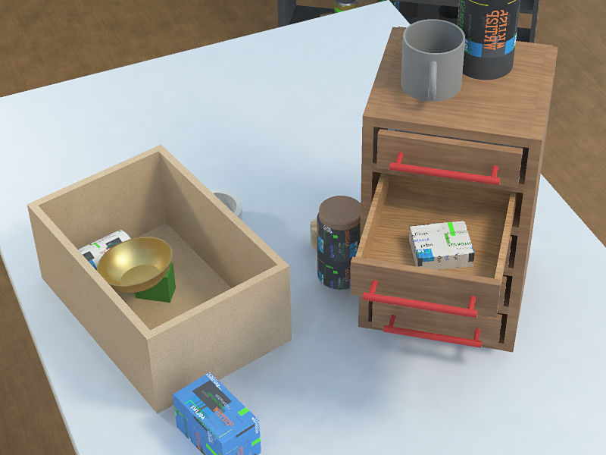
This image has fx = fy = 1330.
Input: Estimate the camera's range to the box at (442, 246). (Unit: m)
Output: approximately 1.92 metres
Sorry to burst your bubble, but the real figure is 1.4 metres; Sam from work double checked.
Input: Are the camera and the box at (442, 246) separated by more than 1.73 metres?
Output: no
